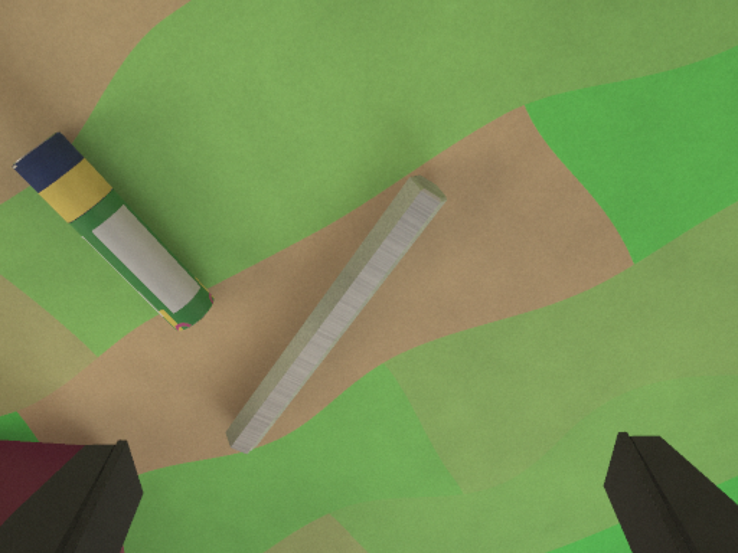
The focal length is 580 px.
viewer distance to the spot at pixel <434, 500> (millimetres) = 168
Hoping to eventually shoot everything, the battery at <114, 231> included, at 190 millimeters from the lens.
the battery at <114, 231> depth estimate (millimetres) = 110
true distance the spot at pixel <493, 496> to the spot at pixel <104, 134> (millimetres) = 137
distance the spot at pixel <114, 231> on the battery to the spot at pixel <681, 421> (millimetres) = 145
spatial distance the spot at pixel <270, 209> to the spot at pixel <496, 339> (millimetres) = 61
